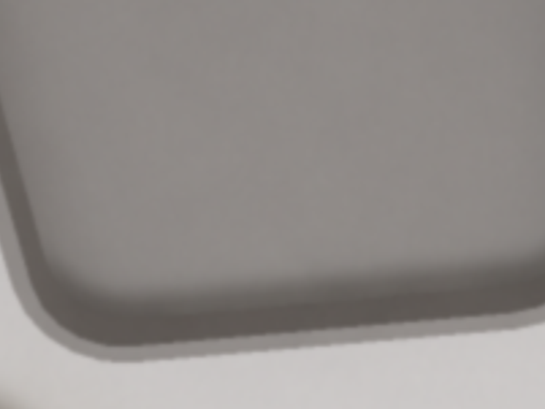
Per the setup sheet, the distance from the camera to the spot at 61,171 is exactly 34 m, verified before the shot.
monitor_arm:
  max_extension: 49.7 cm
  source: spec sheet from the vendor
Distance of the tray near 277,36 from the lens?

~31.8 cm

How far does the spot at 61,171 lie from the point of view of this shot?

It looks closer to 34.3 cm, so I'd double-check that 34 m.

